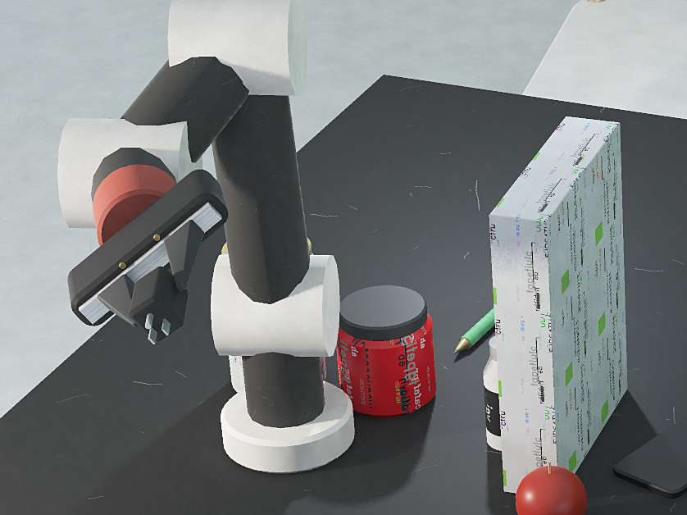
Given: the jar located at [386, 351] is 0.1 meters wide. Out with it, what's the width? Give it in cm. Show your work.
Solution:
True size: about 10.0 cm (as stated)
There's nothing to calculate: the width is 10.0 cm.
